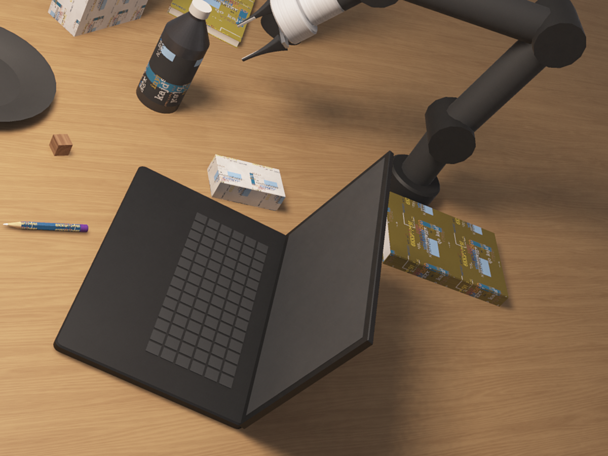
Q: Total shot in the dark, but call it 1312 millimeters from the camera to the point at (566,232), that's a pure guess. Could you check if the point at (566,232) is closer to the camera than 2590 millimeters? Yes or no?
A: yes
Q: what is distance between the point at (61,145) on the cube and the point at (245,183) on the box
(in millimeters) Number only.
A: 267
